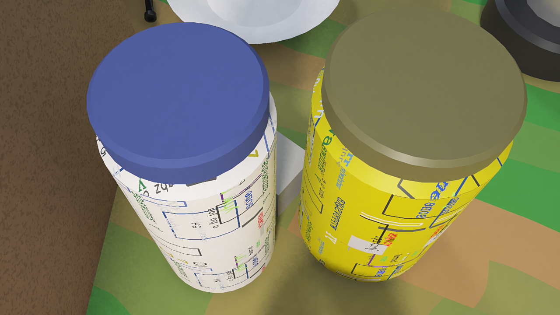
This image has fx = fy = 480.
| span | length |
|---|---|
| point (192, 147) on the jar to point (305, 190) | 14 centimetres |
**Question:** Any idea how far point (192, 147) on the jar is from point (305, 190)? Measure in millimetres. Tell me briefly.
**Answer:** Taking depth into account, point (192, 147) on the jar and point (305, 190) are 140 mm apart.

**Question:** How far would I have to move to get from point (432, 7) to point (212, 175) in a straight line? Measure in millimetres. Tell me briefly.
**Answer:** The distance from point (432, 7) to point (212, 175) is 410 mm.

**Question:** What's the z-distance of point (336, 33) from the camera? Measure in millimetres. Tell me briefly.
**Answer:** The z-distance from the camera to point (336, 33) is 500 mm.

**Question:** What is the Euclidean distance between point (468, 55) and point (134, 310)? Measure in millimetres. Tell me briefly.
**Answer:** From point (468, 55) to point (134, 310) it is 291 mm.

